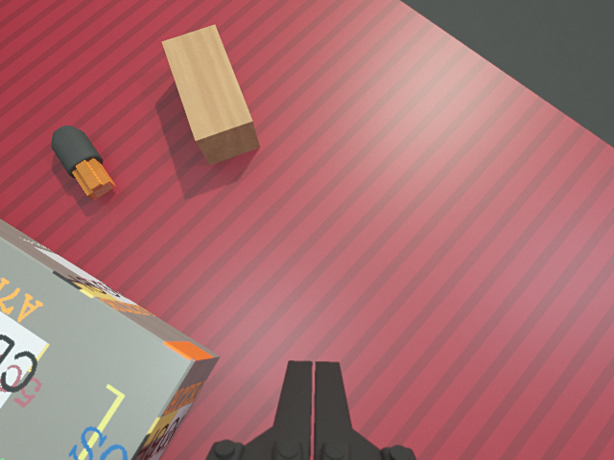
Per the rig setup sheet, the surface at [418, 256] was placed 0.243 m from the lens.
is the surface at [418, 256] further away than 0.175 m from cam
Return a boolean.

True

